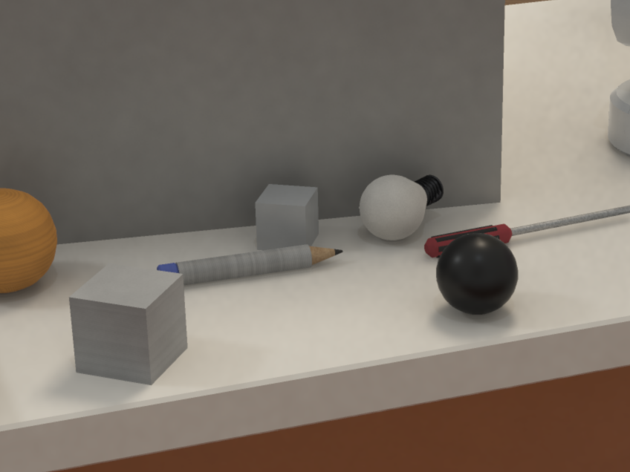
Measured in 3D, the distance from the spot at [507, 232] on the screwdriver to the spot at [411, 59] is 11.6 centimetres.
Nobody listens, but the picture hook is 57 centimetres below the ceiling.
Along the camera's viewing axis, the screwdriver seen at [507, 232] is 92 centimetres out.
